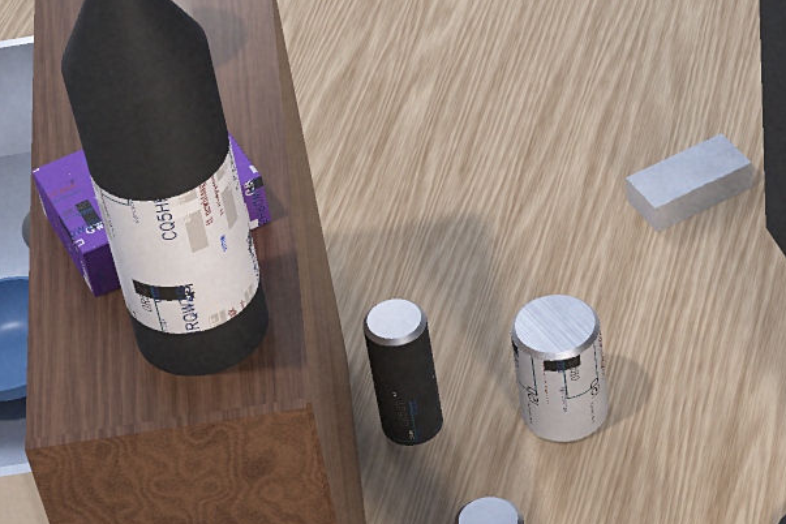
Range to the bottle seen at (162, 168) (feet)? The depth is 4.8ft.
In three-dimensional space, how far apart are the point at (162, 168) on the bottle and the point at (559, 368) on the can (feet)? Roughly 2.2ft.
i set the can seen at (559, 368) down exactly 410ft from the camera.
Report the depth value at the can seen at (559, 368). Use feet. Roughly 6.6ft. The 410ft figure must have the wrong number or unit.
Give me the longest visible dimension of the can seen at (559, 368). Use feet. around 0.4ft
